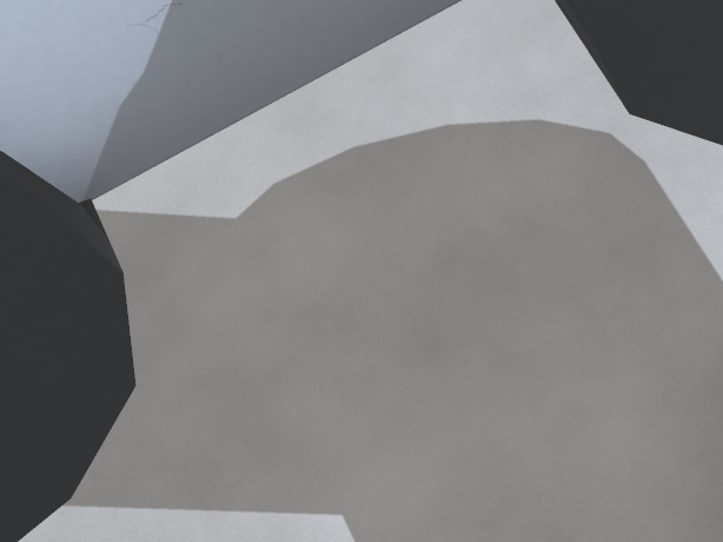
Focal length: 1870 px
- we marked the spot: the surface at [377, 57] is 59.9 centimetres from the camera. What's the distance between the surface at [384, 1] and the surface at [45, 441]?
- 7.2 centimetres
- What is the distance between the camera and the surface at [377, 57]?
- 59.9 centimetres
